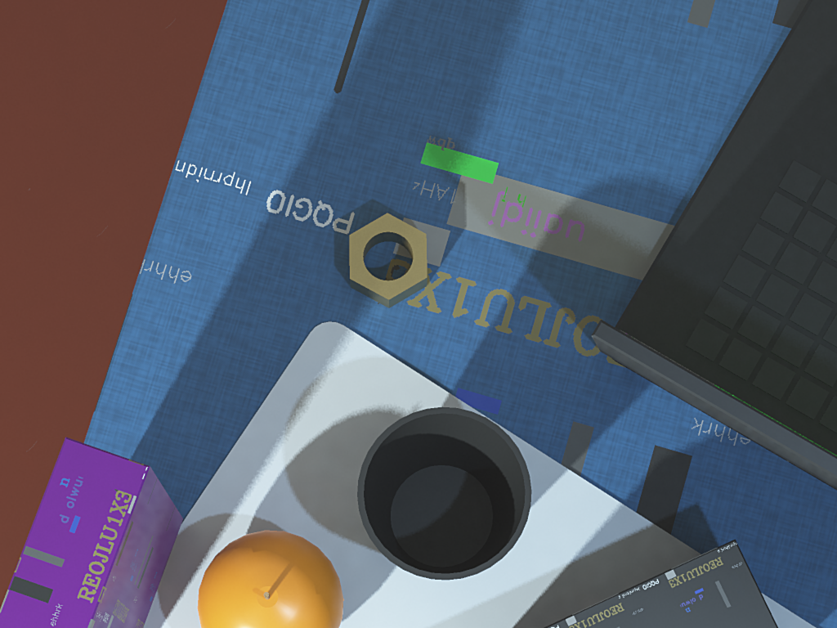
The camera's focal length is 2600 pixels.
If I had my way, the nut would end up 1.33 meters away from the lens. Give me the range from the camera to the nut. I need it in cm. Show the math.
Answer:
Real size ≈ 3.8 cm
Edge pixels: (350, 261), (426, 259)
Size in the image = sqrt((426 - 350)^2 + (261 - 259)^2) = 76 px
Depth = focal length * real size / size in the image = 2600 * 3.8 / 76 = 130.0 cm
